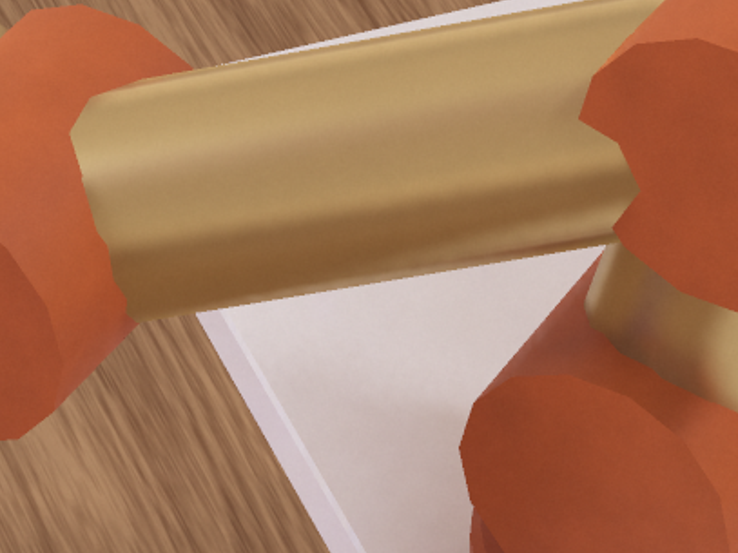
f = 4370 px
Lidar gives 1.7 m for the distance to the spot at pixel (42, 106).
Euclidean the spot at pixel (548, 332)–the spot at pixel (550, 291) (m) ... 0.26
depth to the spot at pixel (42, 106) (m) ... 1.7
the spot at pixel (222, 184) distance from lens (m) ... 1.67
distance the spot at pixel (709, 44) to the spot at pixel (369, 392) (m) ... 0.42
